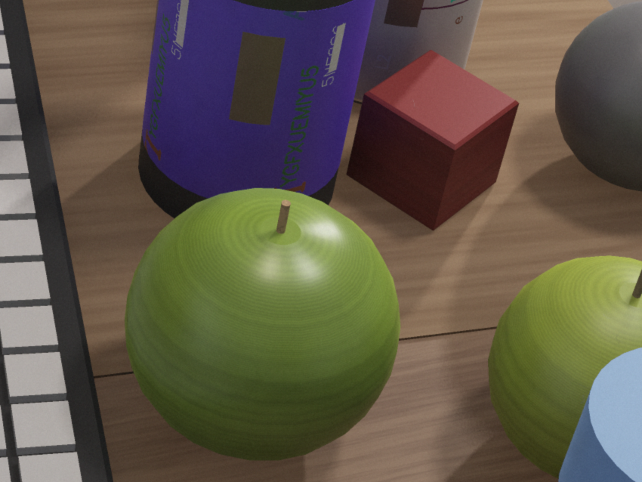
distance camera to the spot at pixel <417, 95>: 0.61m
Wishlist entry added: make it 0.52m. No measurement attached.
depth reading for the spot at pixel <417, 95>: 0.61m
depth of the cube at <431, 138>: 0.6m
